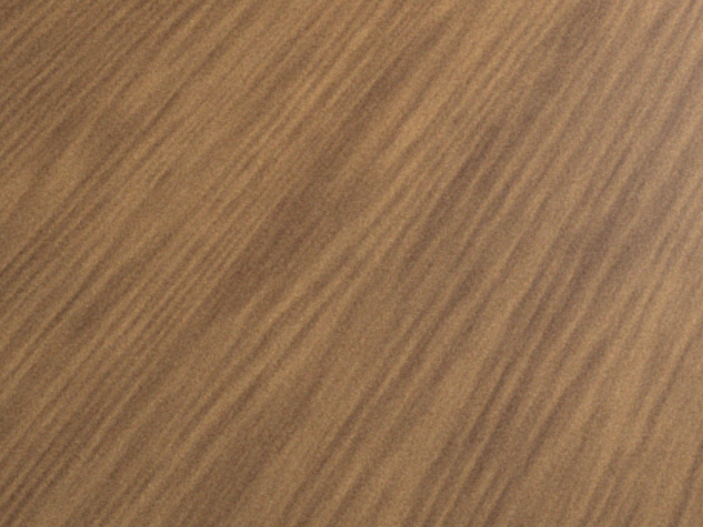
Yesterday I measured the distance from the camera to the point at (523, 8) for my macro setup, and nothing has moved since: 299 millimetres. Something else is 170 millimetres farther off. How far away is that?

469 millimetres

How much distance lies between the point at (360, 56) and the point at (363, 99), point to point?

about 20 millimetres

